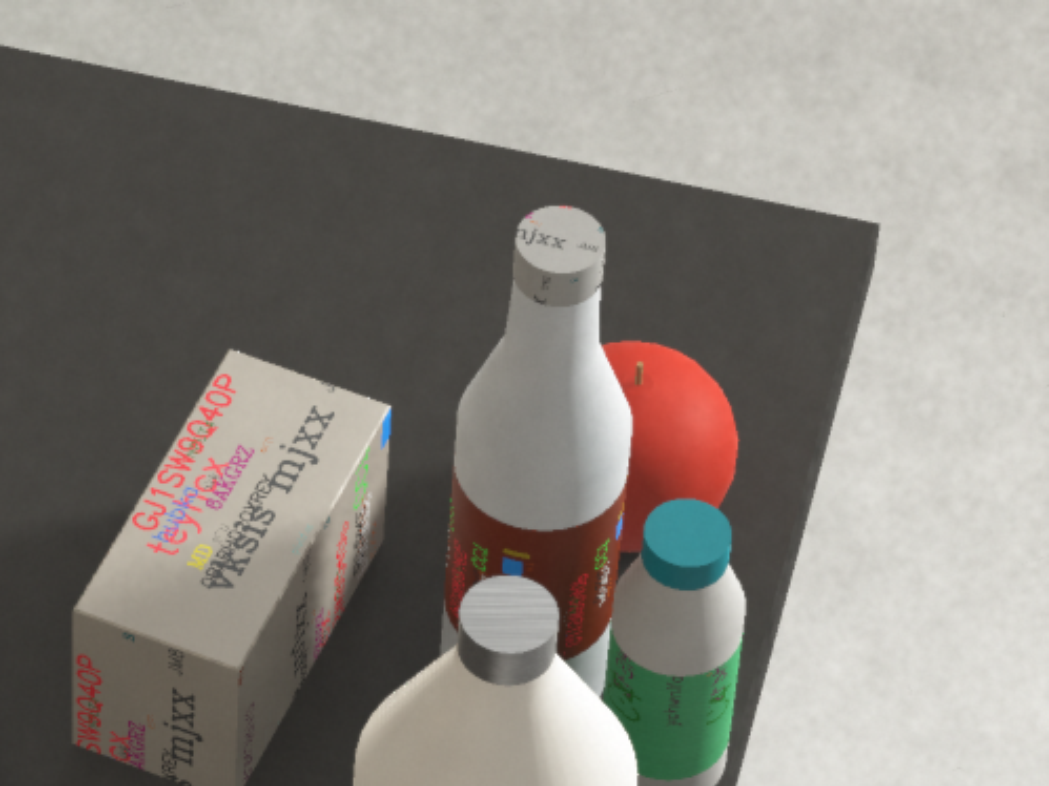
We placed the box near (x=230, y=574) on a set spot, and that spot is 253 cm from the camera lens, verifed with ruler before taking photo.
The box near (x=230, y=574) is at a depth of 253 cm.
